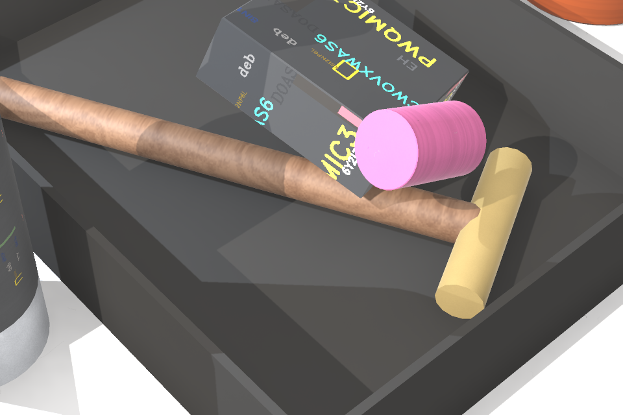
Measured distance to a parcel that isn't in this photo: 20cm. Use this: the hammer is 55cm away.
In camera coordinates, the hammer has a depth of 55cm.
